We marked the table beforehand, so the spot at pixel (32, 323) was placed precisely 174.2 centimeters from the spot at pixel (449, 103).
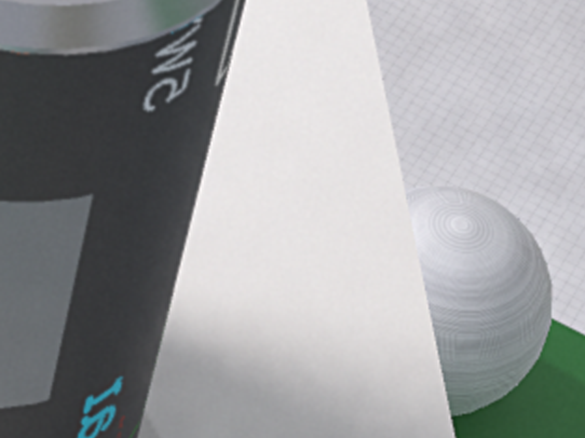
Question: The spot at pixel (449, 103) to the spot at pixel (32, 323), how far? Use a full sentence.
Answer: The Euclidean distance from the spot at pixel (449, 103) to the spot at pixel (32, 323) measures 174.2 centimeters.

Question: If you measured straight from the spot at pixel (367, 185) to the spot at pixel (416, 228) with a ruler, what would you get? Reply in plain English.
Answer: Straight-line distance, the spot at pixel (367, 185) to the spot at pixel (416, 228): 21.8 centimeters.

